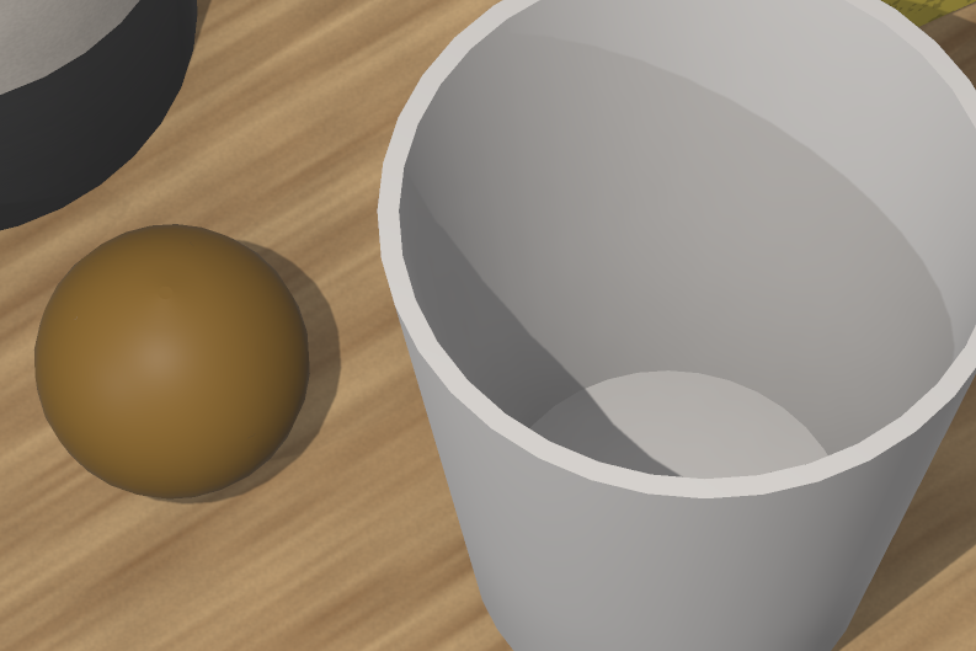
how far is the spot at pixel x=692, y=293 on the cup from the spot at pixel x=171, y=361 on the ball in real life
about 8.4 centimetres

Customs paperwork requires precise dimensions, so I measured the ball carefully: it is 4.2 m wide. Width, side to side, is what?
It looks closer to 4.2 centimetres, so I'd double-check that 4.2 m.

